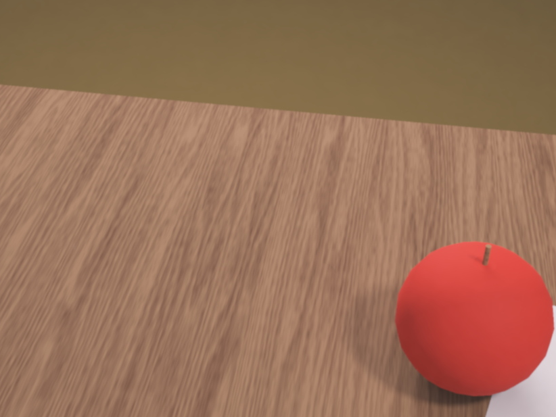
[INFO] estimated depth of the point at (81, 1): 227.7 cm
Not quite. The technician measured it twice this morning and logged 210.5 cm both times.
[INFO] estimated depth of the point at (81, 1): 210.5 cm
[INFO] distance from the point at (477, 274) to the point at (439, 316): 2.4 cm
